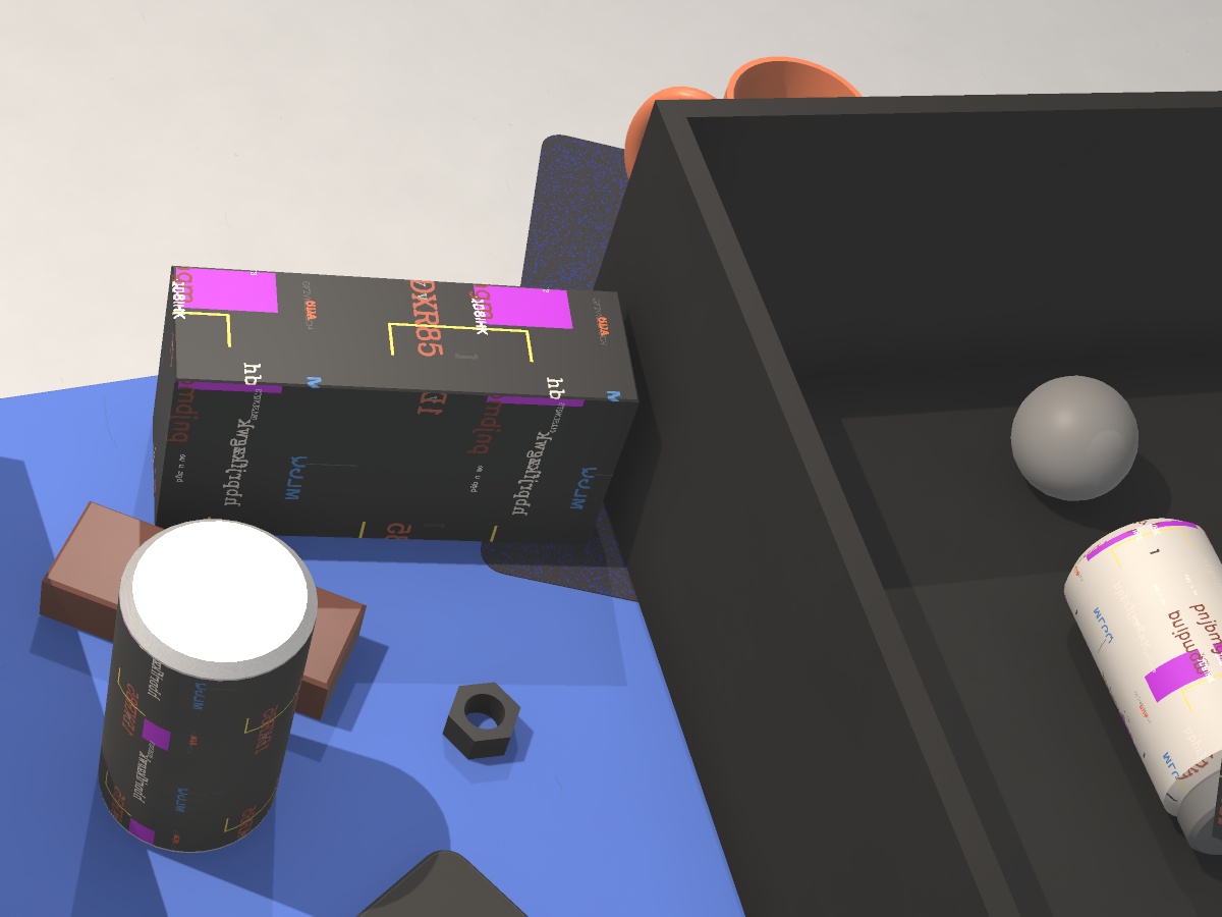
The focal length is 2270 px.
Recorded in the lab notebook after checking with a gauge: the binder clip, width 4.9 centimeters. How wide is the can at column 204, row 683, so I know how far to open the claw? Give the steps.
Depth ≈ 77.5 cm
Opposite edges: (110, 674), (297, 698)
Apparent span = √((297 − 110)² + (698 − 674)²) = 189 px
Real span = depth × apparent span ÷ focal length = 77.5 × 189 ÷ 2270 = 6.5 cm
